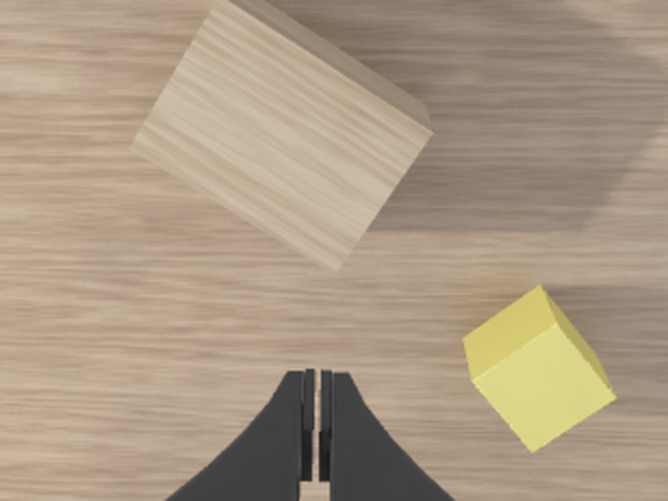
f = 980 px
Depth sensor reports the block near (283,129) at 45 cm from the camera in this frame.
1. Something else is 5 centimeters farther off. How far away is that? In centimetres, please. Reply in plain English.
It works out to 50 centimeters.
